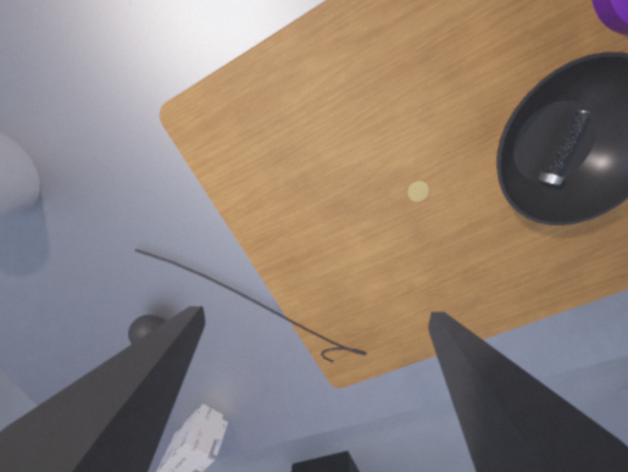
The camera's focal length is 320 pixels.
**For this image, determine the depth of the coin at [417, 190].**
314 mm.

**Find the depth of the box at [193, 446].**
380 mm.

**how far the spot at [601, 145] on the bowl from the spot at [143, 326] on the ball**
479 mm.

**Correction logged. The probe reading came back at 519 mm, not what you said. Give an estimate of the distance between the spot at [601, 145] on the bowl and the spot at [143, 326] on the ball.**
519 mm.

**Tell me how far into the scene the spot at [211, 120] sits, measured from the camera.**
329 mm.

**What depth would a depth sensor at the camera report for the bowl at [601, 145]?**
310 mm.

